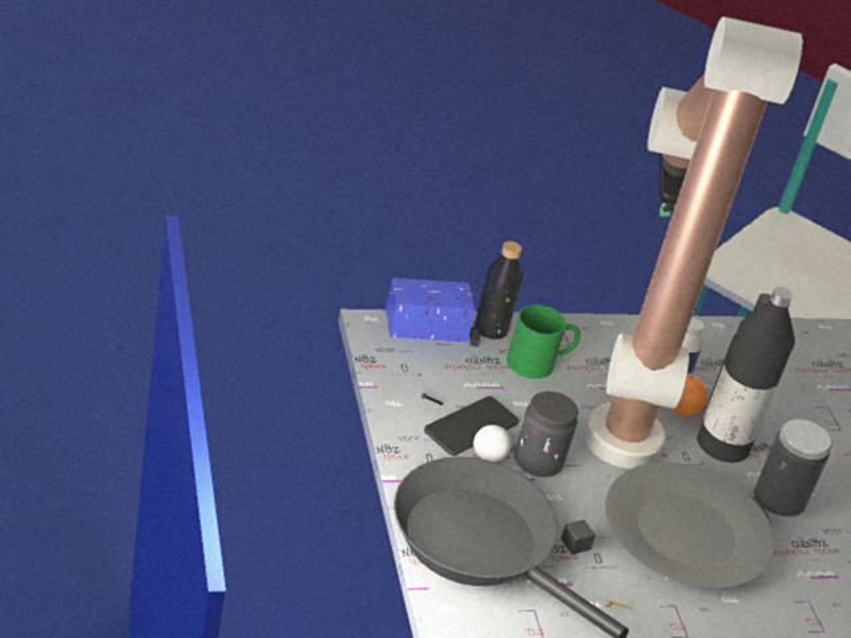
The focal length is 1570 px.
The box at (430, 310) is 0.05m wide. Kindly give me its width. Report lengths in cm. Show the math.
Actual size ≈ 5.0 cm (from the question)
Answer: 5.0 cm
